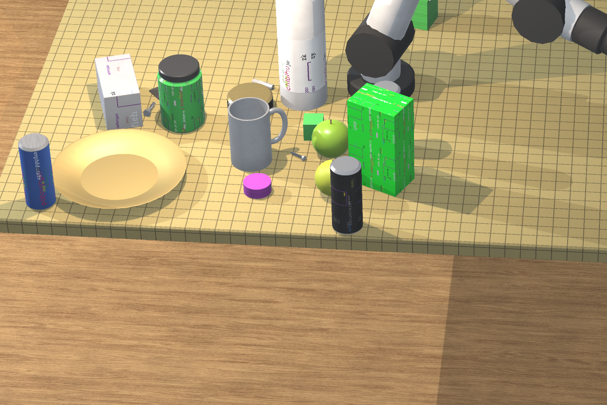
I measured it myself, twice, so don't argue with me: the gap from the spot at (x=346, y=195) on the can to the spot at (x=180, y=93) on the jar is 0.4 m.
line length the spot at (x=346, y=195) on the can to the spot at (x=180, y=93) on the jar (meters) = 0.4
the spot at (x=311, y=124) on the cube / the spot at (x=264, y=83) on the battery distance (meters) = 0.18
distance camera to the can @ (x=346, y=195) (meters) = 3.58
